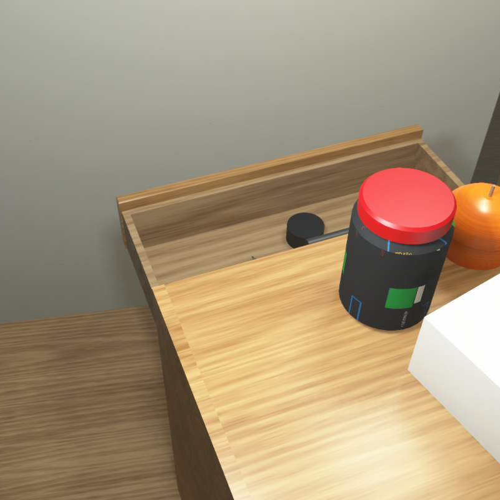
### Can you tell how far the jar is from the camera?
44 centimeters

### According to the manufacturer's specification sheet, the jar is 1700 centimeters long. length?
Roughly 11.6 centimeters. The 1700 centimeters figure must have the wrong number or unit.

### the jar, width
6.6 centimeters

